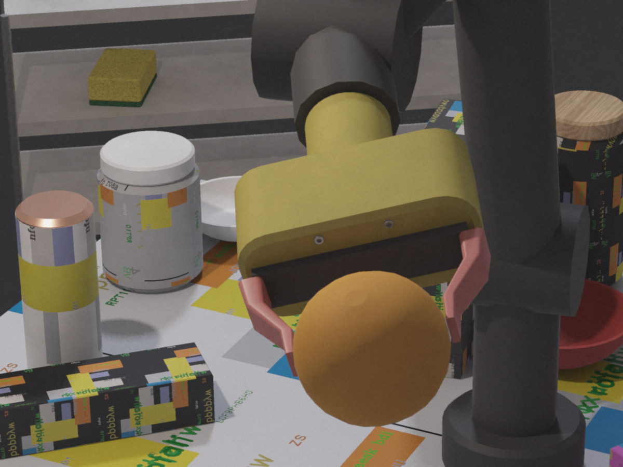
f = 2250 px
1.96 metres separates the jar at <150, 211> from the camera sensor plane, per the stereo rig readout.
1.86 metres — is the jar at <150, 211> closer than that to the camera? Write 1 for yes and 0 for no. 0
